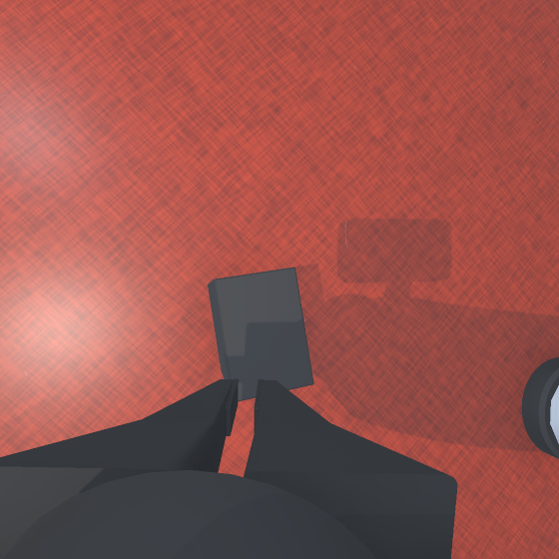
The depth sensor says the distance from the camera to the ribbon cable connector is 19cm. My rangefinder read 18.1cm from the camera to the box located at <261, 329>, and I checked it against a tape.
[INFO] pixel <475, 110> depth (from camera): 30.8cm
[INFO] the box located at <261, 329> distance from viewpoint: 18.1cm
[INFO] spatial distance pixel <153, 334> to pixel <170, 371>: 2.6cm
